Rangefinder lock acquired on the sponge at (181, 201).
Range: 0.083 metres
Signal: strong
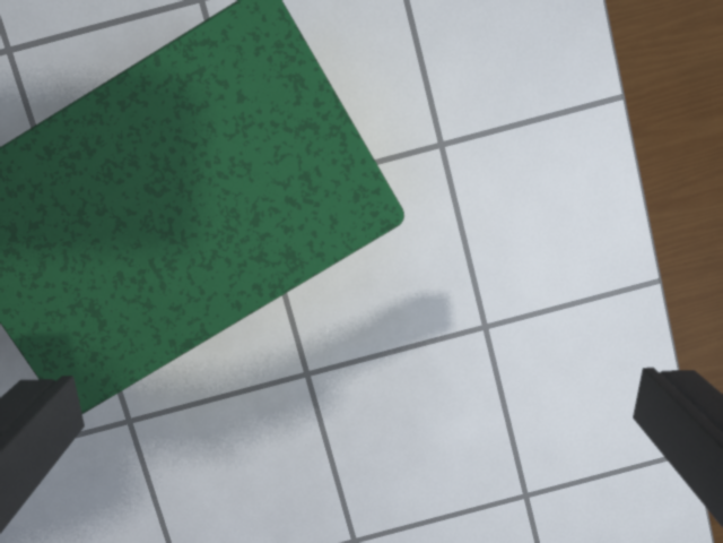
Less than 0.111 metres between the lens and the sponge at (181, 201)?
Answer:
Yes.
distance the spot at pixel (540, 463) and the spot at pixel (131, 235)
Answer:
0.097 metres
